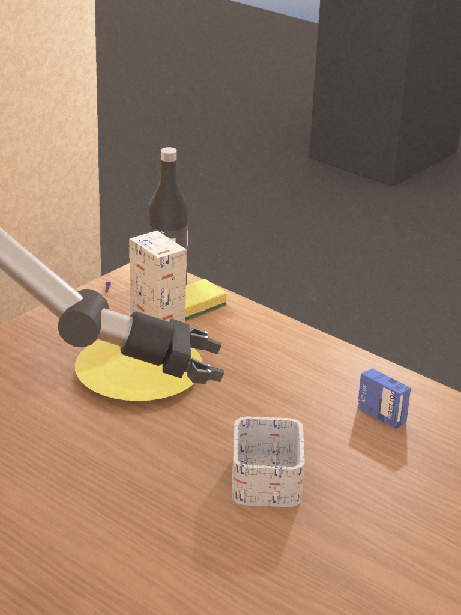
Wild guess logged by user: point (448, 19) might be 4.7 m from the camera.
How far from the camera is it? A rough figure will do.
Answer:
5.1 m
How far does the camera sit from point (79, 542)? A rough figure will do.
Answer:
1.7 m
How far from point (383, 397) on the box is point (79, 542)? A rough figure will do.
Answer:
0.6 m
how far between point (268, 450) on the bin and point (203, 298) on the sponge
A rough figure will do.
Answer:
0.5 m
